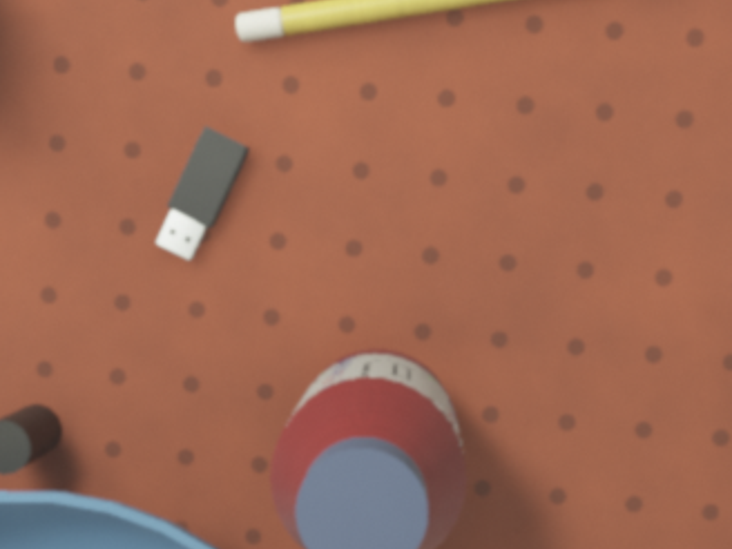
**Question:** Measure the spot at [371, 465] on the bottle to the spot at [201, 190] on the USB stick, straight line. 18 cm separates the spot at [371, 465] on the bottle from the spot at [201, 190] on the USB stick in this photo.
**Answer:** 18 cm

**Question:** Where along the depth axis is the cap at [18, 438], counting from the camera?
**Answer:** It's 44.1 cm away.

